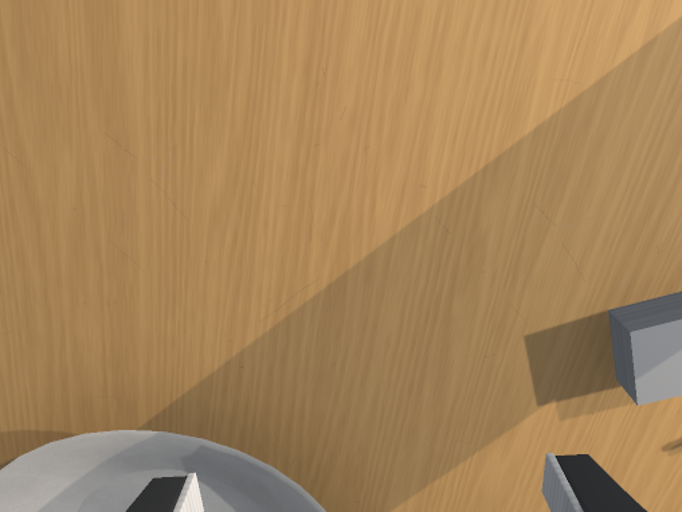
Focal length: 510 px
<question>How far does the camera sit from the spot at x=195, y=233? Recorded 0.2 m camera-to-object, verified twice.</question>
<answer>0.2 m</answer>
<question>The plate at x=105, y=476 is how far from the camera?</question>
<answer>about 0.237 m</answer>
